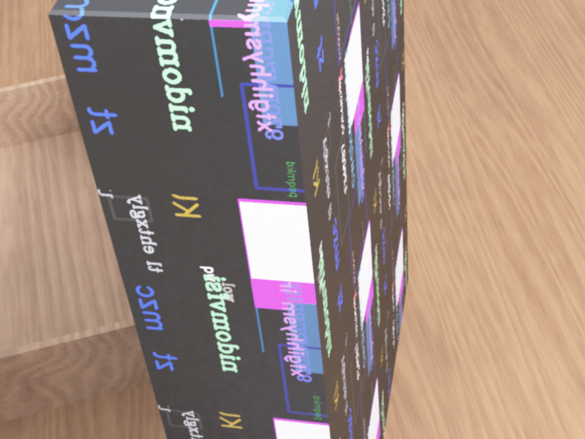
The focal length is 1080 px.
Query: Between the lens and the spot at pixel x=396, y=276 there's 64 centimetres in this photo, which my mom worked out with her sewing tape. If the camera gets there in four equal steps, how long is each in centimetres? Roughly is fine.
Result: That comes to 16 centimetres.
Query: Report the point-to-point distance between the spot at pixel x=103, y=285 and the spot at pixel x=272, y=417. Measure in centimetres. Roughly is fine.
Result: Straight line: 34 centimetres.
